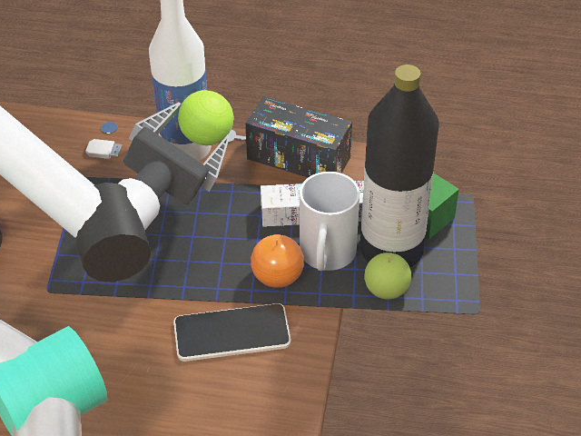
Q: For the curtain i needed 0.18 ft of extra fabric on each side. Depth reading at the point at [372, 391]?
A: 7.7 ft.
